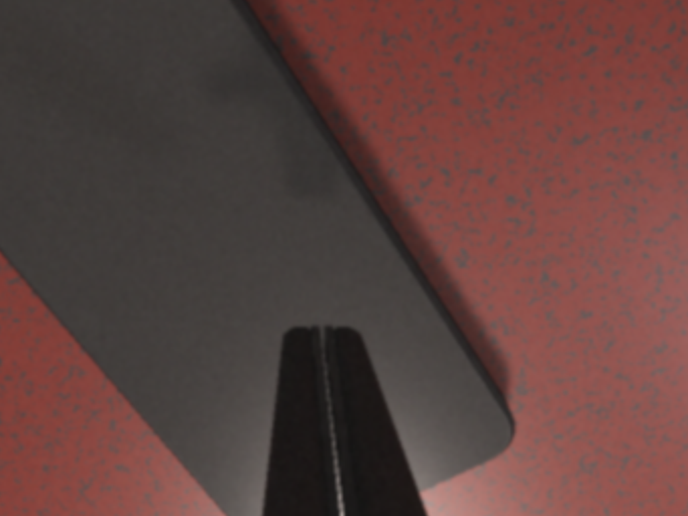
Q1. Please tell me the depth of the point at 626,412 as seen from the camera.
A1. 18.7 centimetres.

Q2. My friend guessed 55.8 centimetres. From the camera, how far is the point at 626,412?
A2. 18.7 centimetres.

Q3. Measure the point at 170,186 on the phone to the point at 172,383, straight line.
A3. 5 centimetres.

